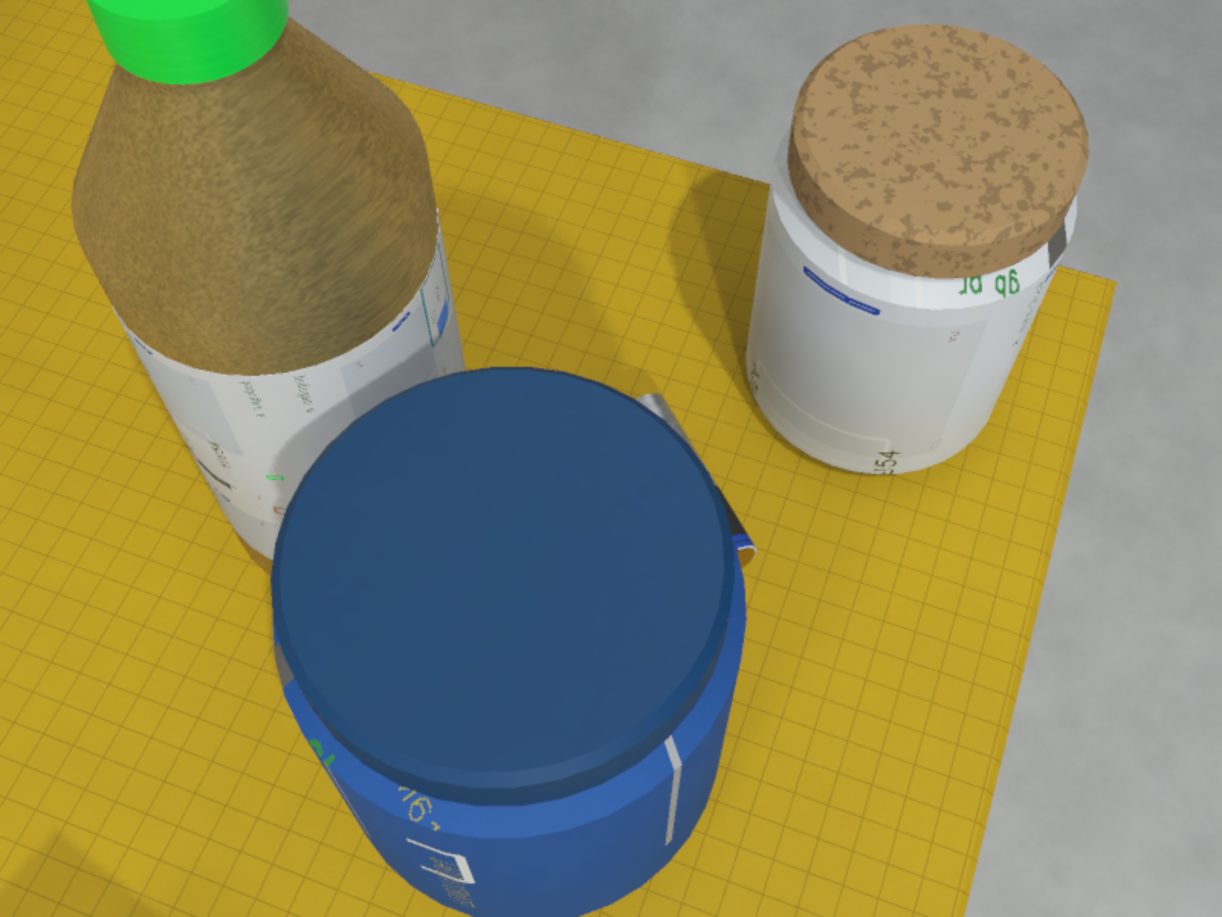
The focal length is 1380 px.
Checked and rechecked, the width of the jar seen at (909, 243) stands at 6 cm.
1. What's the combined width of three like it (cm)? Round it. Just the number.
18
